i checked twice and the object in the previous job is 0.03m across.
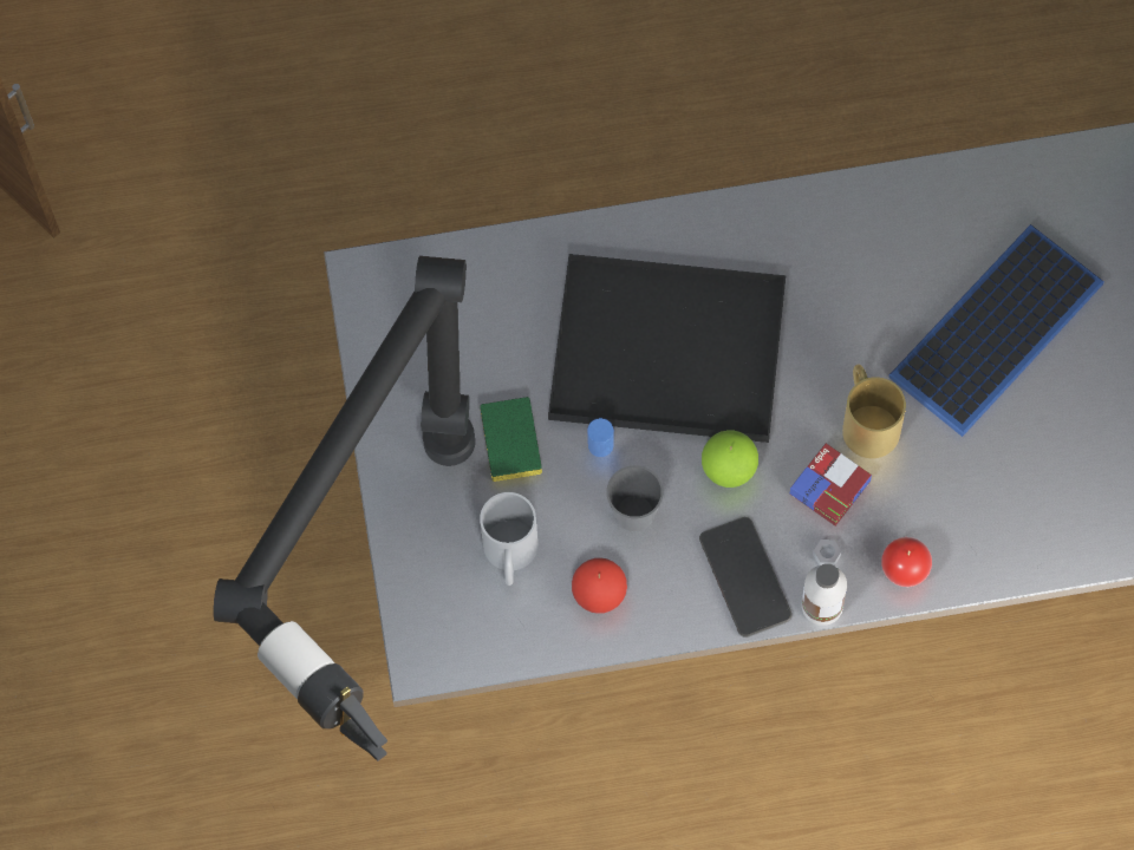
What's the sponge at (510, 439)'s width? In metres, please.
0.07

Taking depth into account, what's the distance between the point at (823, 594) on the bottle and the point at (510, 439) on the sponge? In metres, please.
0.48

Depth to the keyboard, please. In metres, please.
4.47

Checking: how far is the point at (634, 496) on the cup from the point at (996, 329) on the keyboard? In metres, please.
0.55

